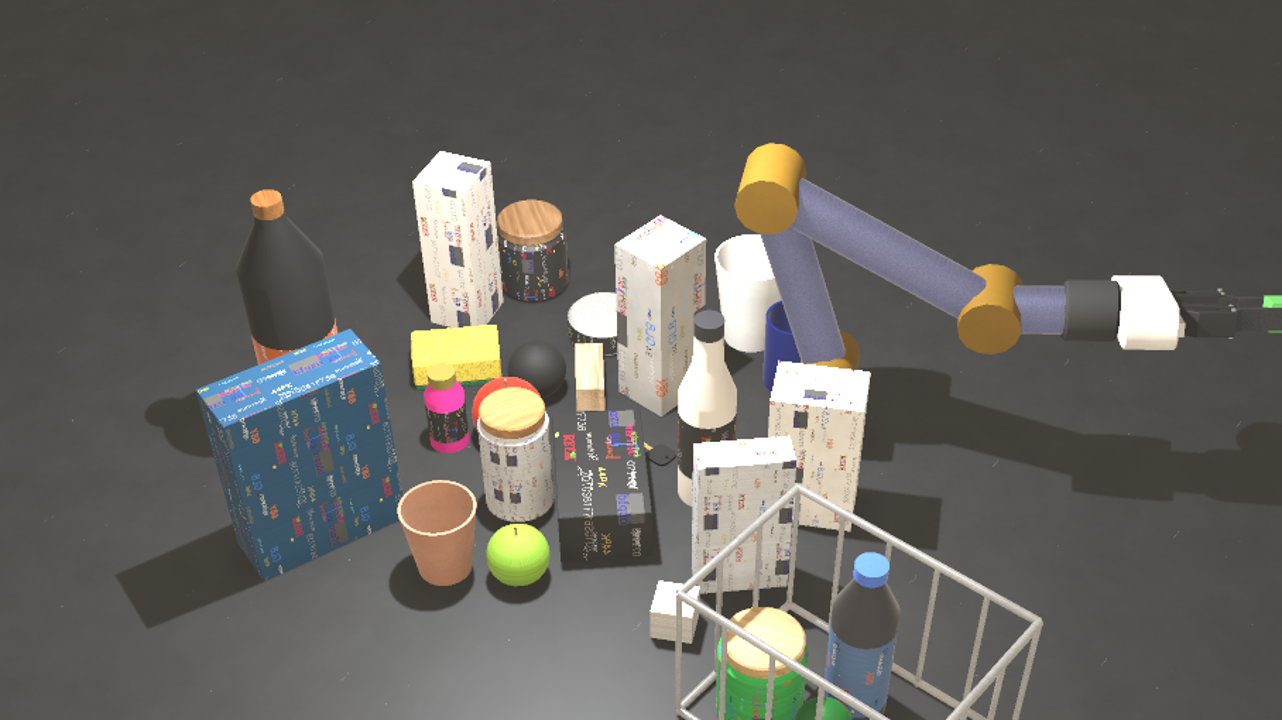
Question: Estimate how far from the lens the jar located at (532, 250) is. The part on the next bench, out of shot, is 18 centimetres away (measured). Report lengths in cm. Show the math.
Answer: Actual size ≈ 7.9 cm
Opposite edges: (498, 253), (564, 248)
Size in pixels = √((564 − 498)² + (253 − 248)²) = 66 px
Focal length ≈ 1590 px
Distance = focal length × actual size / size in pixels = 1590 × 7.9 / 66 = 190.3 cm
